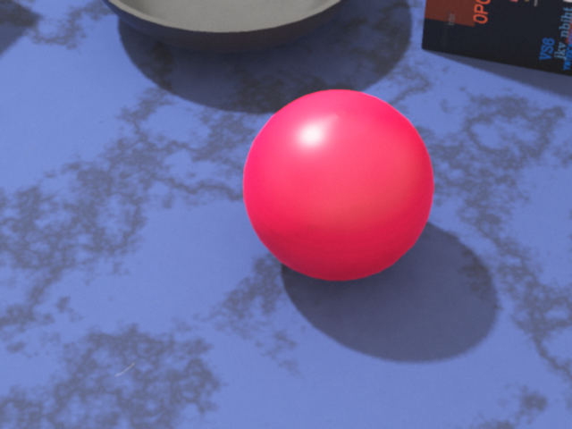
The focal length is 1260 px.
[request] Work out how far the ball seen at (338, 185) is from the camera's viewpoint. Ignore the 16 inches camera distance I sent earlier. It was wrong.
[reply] 16.1 inches from the camera.
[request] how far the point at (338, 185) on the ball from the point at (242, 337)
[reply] Estimated: 2.6 inches.
